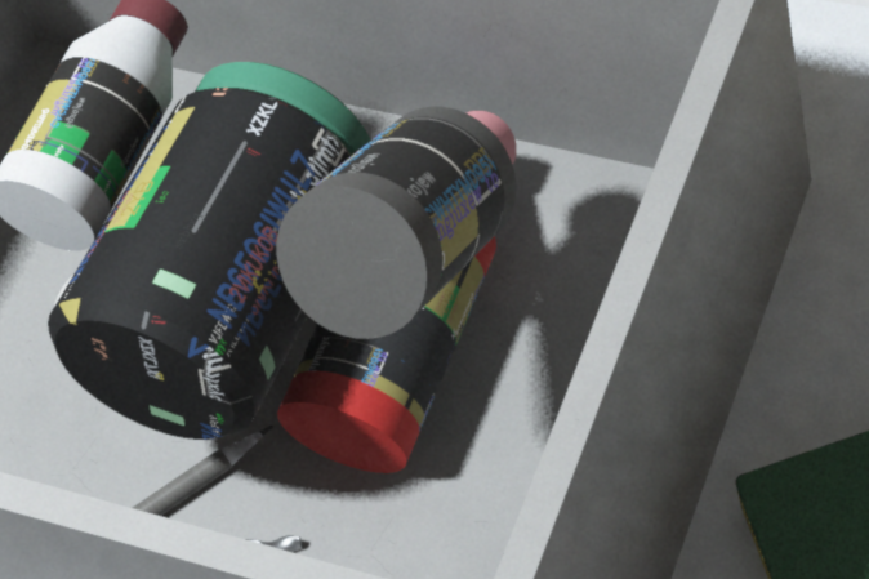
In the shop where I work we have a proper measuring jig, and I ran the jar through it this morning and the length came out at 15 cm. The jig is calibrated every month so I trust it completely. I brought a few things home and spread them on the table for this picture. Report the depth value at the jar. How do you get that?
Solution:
True span ≈ 15.0 cm (given)
Opposite edges: (125, 417), (304, 77)
Span in pixels = sqrt((304 - 125)^2 + (417 - 77)^2) = 384 px
Focal length ≈ 2330 px
Depth = focal length * true span / span in pixels = 2330 * 15.0 / 384 = 91.0 cm
